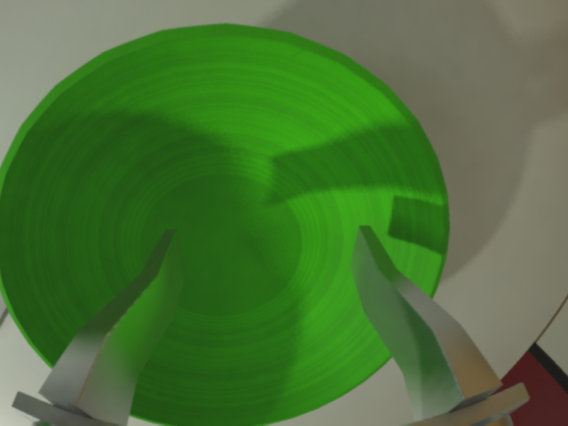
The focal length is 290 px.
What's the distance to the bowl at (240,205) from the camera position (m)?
The camera is 0.124 meters from the bowl at (240,205).

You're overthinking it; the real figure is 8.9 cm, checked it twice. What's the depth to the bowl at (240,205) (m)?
No need to estimate: it's 0.089 meters.

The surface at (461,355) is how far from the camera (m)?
The depth is 0.038 meters.

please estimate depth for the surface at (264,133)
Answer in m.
0.076 meters from the camera.

